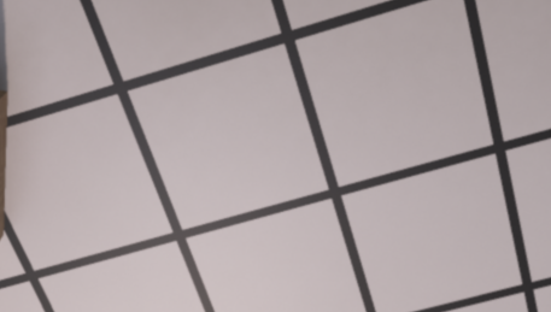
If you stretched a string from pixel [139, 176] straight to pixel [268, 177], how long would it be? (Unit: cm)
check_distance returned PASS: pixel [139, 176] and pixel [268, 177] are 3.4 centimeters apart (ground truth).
3.4 centimeters
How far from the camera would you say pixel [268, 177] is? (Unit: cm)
Approx. 20.1 centimeters
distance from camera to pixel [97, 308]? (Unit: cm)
Approx. 21.6 centimeters
